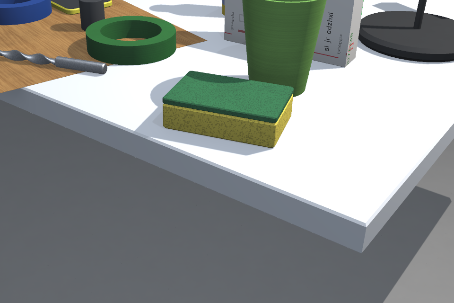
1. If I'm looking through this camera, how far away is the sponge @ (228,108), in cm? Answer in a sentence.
The sponge @ (228,108) sits about 56.3 centimetres away.
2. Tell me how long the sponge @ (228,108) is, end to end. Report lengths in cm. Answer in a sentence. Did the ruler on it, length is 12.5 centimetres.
No need to estimate: it's 12.5 centimetres.
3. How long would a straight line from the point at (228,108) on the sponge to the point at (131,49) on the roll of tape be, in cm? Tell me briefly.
Straight line: 20.7 centimetres.
